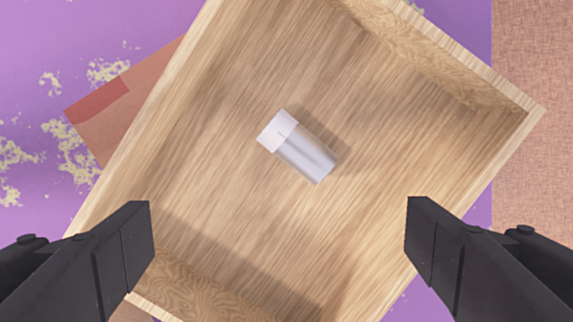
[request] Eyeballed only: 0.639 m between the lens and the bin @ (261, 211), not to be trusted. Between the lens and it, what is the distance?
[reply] 0.317 m.
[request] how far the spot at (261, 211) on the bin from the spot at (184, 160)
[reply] 0.081 m.
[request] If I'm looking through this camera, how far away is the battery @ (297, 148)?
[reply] 0.274 m.
